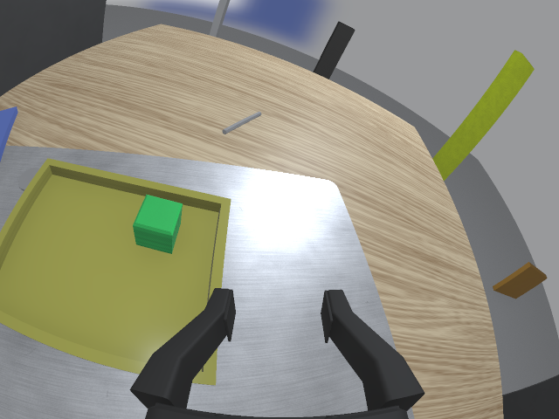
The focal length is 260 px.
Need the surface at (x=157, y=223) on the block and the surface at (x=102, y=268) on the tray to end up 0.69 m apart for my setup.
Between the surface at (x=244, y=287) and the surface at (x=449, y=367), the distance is 0.206 m.
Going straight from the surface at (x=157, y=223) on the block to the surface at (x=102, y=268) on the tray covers 0.048 m.
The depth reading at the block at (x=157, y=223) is 0.136 m.
